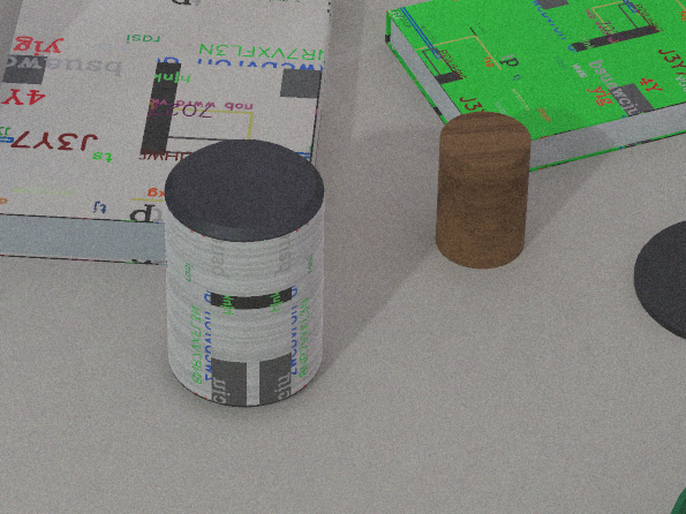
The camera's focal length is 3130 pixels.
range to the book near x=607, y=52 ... 1.67 meters
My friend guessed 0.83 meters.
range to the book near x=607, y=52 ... 1.67 meters
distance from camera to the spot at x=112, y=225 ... 1.55 meters
